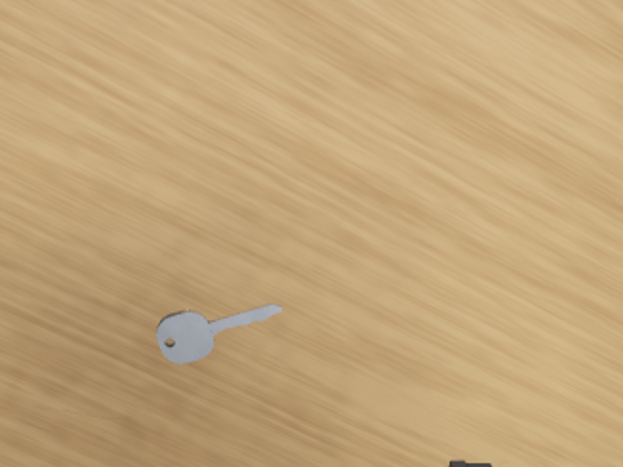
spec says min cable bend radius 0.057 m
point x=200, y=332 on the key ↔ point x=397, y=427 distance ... 0.094 m
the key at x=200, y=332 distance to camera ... 0.323 m
